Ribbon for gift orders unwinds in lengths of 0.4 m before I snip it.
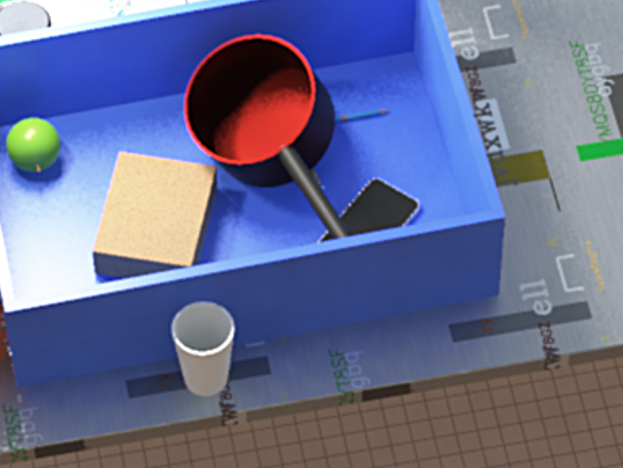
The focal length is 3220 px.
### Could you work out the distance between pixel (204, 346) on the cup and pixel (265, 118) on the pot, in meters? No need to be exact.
about 0.3 m

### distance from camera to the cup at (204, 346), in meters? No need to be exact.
about 3.9 m

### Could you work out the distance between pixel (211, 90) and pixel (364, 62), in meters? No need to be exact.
about 0.2 m

